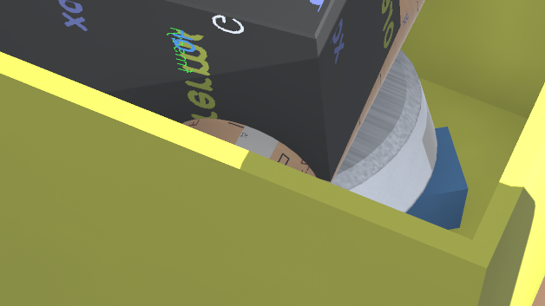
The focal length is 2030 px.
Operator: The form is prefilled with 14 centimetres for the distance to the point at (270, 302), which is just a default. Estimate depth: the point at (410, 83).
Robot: ~69.7 centimetres
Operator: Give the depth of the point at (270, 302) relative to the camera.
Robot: ~54.6 centimetres
